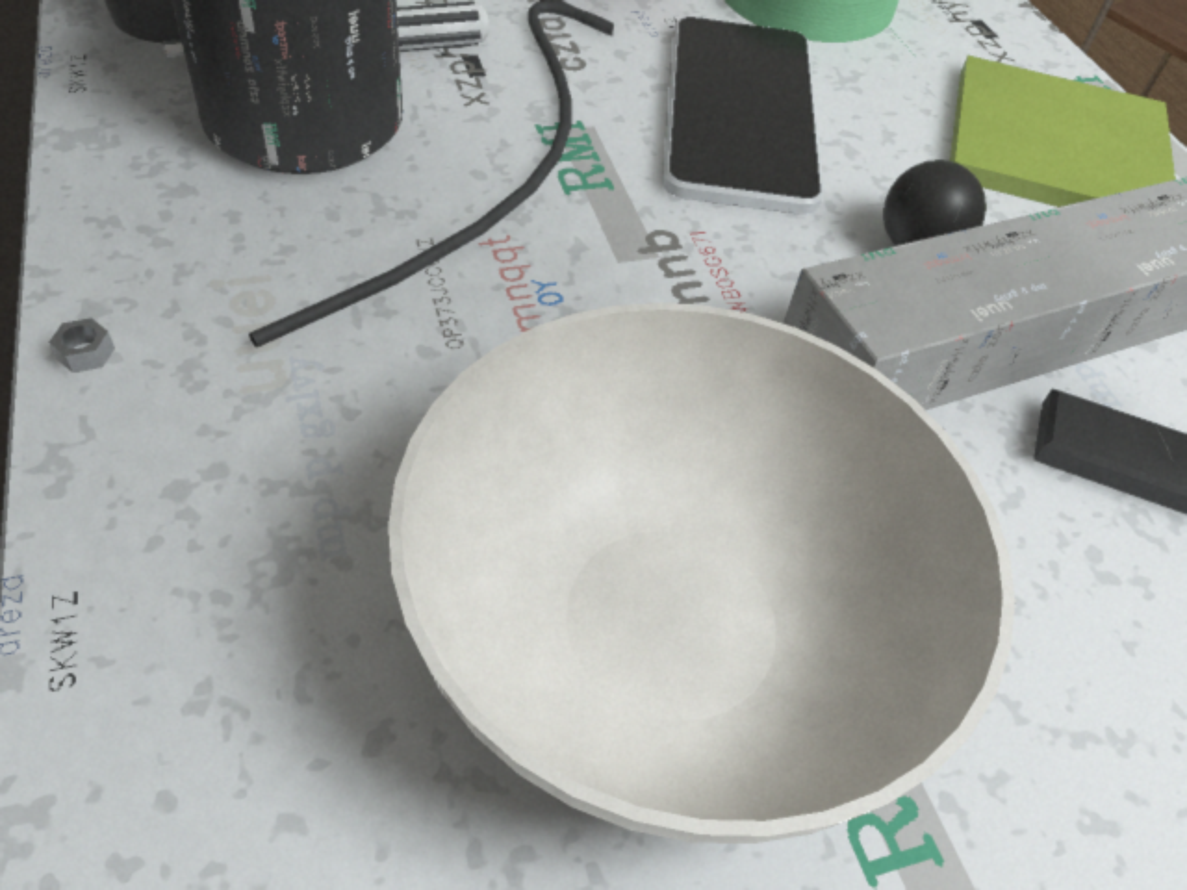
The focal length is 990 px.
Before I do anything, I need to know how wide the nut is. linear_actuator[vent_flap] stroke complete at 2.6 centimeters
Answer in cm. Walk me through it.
Depth ≈ 33.1 cm
Opposite edges: (60, 328), (105, 364)
Size in the image = sqrt((105 - 60)^2 + (364 - 328)^2) = 58 px
True size = depth * size in the image / focal length = 33.1 * 58 / 990 = 1.9 cm
